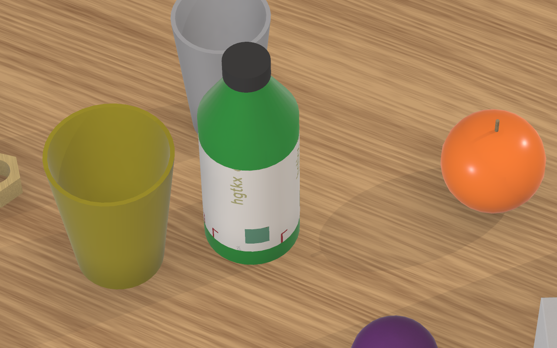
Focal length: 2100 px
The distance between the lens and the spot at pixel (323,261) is 1.4 m.
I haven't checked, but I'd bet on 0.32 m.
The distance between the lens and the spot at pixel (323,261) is 1.4 m.
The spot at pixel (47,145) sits 1.32 m from the camera.
